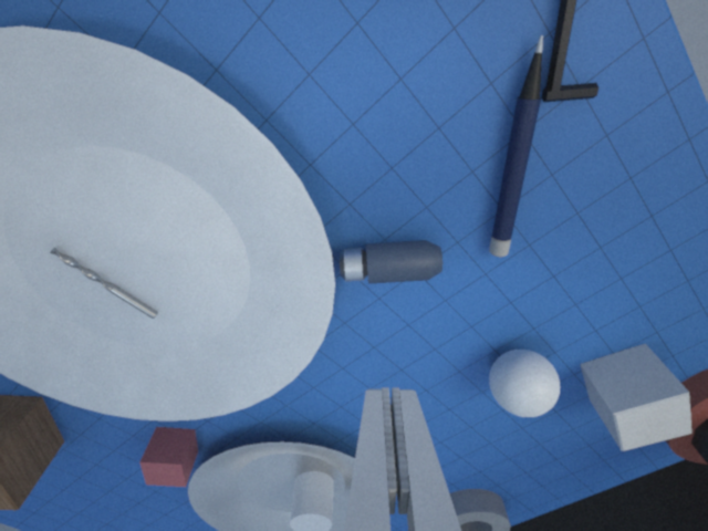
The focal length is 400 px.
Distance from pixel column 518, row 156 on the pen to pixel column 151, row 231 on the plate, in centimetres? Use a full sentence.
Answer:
Measured in 3D, the distance from pixel column 151, row 231 on the plate to pixel column 518, row 156 on the pen is 18.3cm.
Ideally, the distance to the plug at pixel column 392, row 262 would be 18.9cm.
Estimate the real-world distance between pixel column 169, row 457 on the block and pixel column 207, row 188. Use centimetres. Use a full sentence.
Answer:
The segment joining pixel column 169, row 457 on the block and pixel column 207, row 188 has a length of 20cm.
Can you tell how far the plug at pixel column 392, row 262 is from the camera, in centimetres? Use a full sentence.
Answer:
Measured from the camera, the plug at pixel column 392, row 262 is 19.6cm away.
